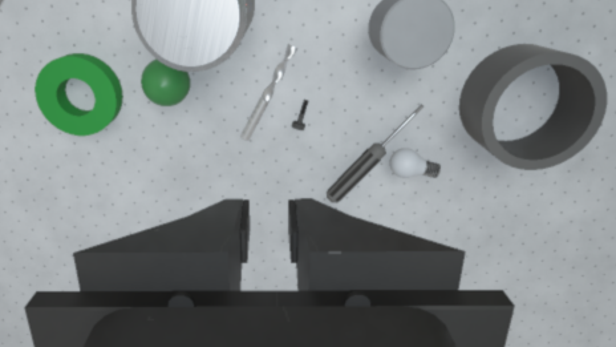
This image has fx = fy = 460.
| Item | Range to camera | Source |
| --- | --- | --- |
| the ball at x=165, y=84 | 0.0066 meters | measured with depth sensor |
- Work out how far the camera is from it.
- Roughly 0.347 meters. The 0.0066 meters figure must have the wrong number or unit.
